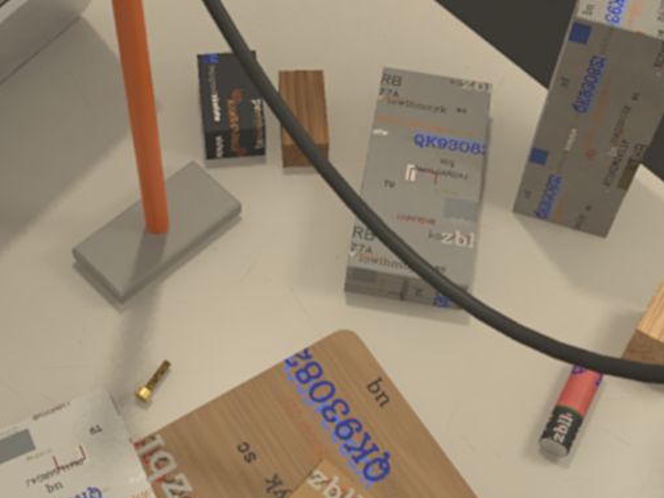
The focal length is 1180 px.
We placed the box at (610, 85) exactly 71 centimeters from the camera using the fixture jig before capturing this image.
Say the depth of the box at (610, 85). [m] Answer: 0.71
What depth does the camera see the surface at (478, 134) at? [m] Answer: 0.837
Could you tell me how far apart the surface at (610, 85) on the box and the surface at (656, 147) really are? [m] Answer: 1.176
